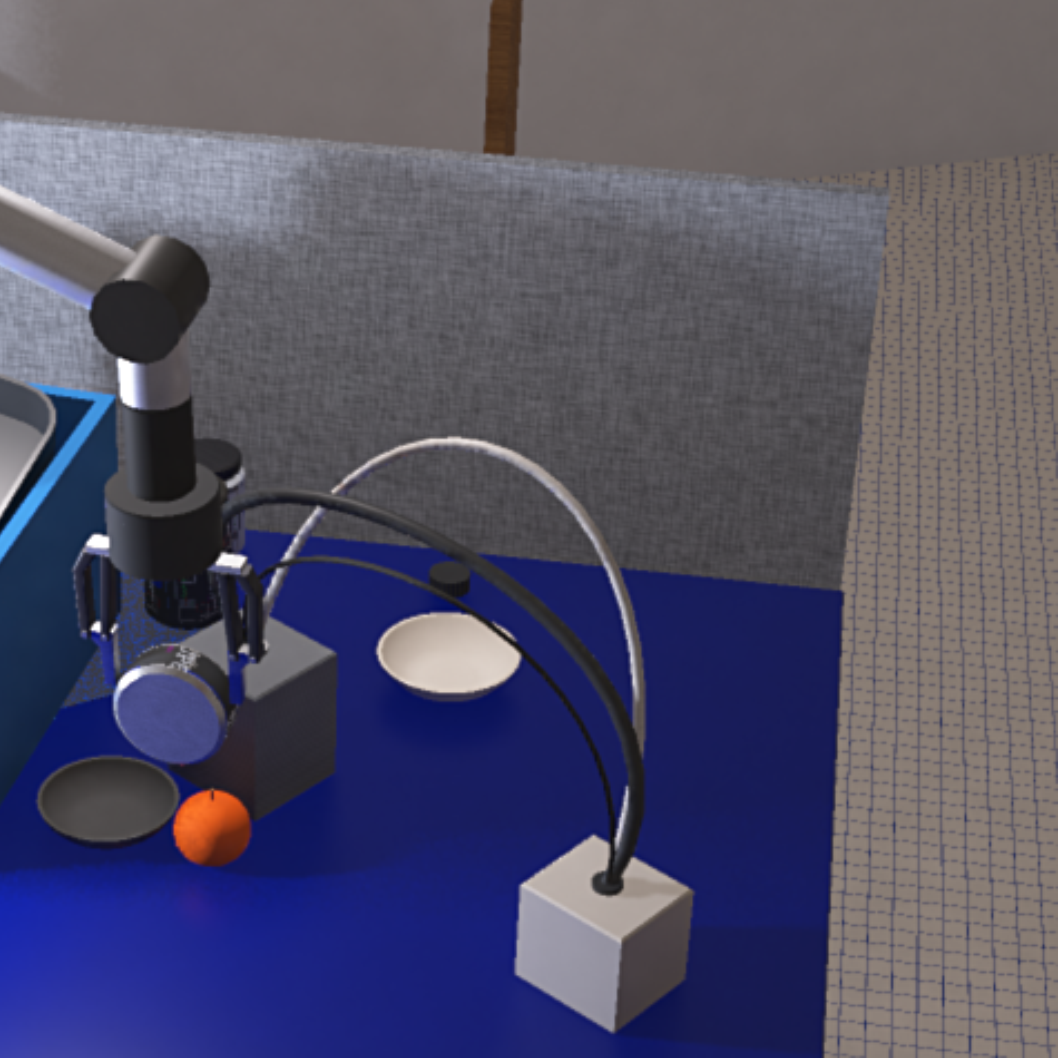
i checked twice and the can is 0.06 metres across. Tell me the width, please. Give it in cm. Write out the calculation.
True span = 6.0 cm (from the question)
There's nothing to calculate: the width is 6.0 cm.
